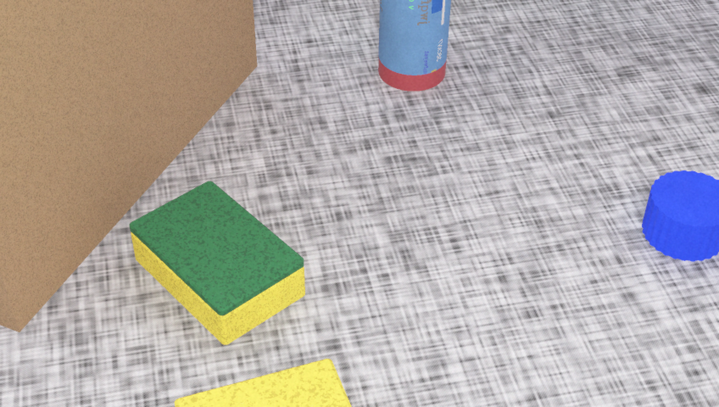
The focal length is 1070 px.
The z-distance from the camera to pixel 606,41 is 0.87 metres.
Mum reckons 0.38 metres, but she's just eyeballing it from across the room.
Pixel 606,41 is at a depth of 0.87 metres.
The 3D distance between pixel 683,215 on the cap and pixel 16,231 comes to 0.4 metres.
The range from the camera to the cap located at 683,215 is 0.68 metres.
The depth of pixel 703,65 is 0.85 metres.
